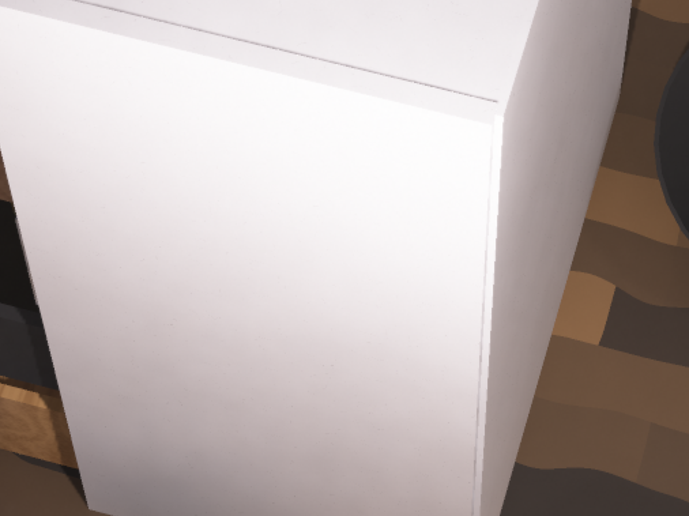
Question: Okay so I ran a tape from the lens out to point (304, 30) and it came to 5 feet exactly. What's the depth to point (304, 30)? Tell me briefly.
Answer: The z-distance from the camera to point (304, 30) is 5 feet.

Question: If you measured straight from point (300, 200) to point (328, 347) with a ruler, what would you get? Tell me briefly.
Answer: From point (300, 200) to point (328, 347) it is 0.6 feet.

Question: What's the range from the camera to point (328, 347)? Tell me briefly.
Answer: The camera is separated from point (328, 347) by 5.9 feet.

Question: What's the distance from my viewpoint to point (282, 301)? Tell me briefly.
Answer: Point (282, 301) is at a depth of 5.7 feet.

